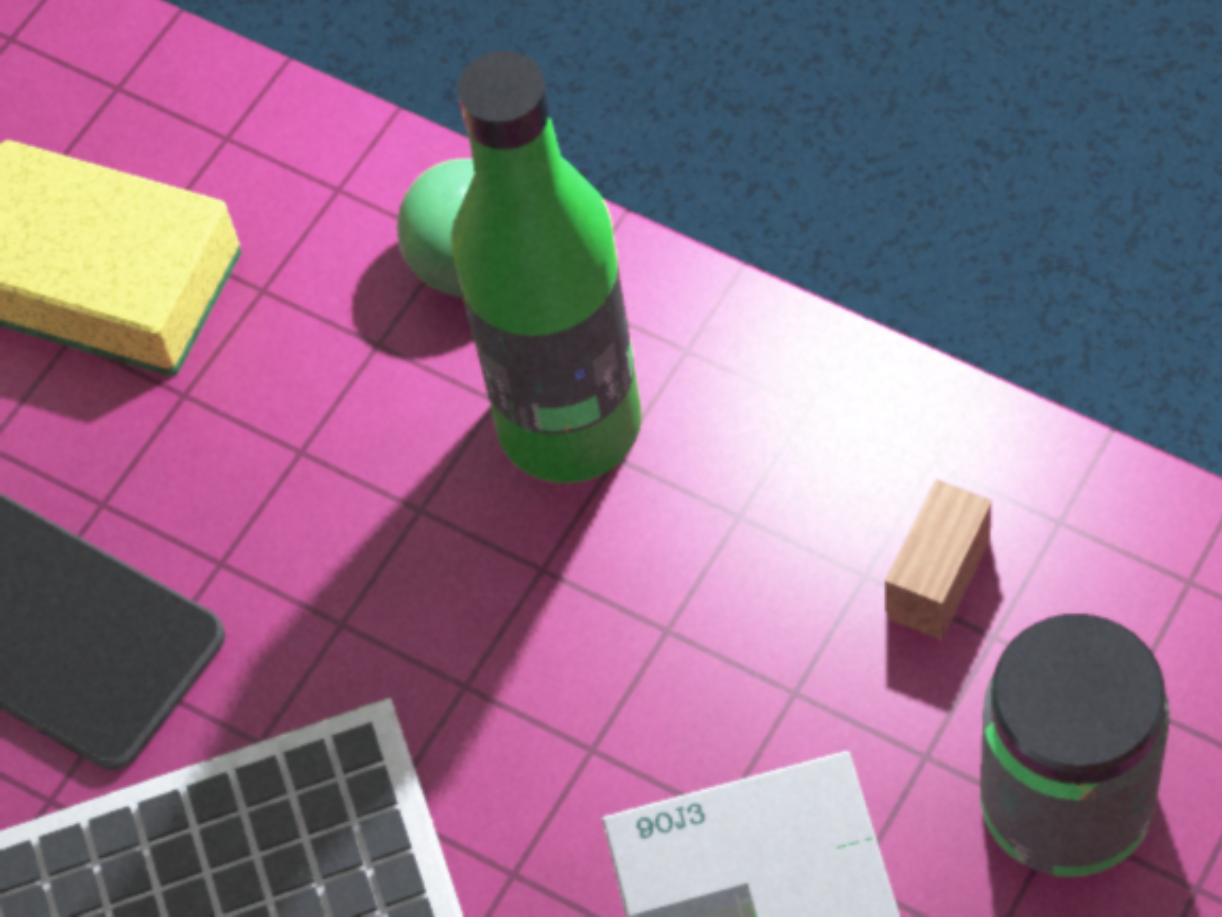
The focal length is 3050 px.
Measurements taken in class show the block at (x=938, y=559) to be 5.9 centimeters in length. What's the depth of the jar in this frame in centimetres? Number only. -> 110.1
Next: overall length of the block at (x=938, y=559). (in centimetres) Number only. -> 5.9
